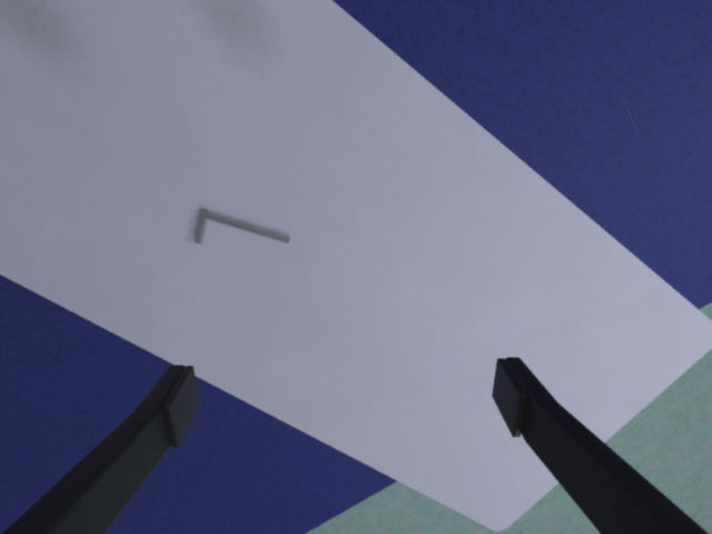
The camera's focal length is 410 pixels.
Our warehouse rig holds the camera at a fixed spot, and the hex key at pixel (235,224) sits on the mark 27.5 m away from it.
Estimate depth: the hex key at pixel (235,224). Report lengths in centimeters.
That 27.5 m doesn't fit this picture. I'd estimate 27.5 centimeters.
